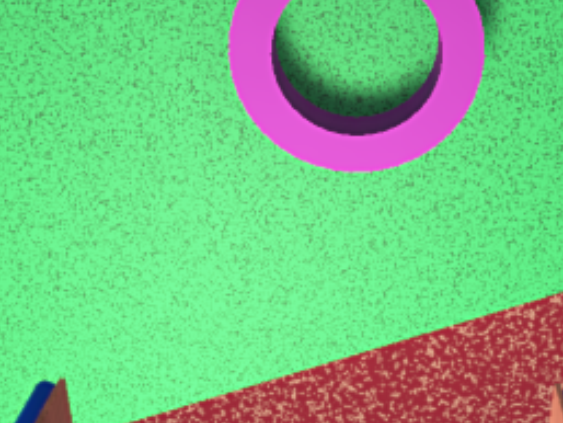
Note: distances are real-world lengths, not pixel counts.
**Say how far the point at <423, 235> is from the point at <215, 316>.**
approximately 122 mm

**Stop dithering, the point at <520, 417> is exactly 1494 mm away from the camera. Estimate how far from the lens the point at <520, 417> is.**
1494 mm

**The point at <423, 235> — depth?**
approximately 443 mm

